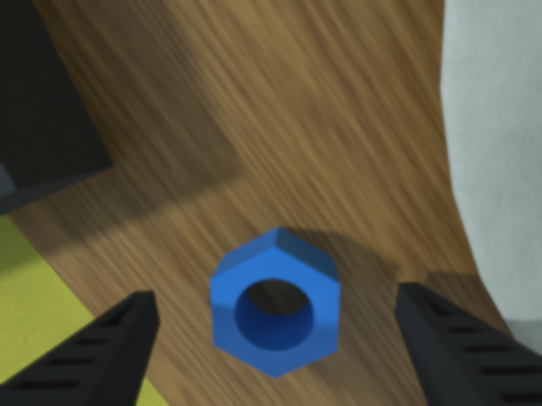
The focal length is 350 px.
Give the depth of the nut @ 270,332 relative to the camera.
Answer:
9.9 cm.
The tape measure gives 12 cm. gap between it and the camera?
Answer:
12 cm.
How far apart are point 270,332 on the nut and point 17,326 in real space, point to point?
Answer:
10.4 cm.
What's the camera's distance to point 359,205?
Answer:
11.9 cm.
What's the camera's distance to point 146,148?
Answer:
12 cm.
